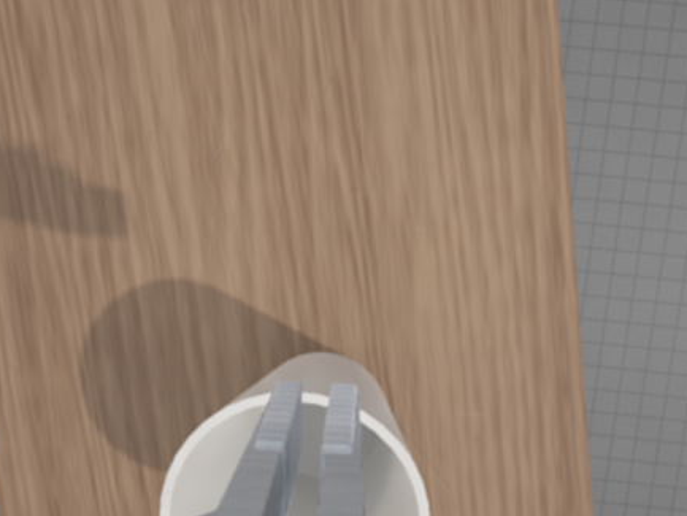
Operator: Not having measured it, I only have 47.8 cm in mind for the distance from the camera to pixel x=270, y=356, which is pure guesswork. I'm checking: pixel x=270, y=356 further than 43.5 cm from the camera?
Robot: nope
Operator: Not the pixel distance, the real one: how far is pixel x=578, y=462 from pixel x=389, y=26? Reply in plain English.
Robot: Around 21 cm.
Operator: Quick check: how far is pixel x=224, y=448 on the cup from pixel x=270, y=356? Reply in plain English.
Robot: That's roughly 5.3 cm.
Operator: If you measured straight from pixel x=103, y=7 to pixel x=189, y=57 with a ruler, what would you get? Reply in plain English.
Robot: 4.2 cm
